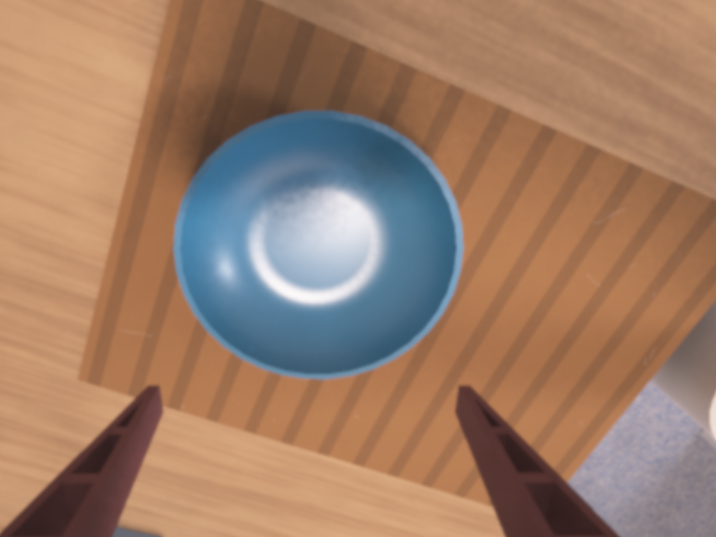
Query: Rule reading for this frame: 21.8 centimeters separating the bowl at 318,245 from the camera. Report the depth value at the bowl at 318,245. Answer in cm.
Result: 21.8 centimeters
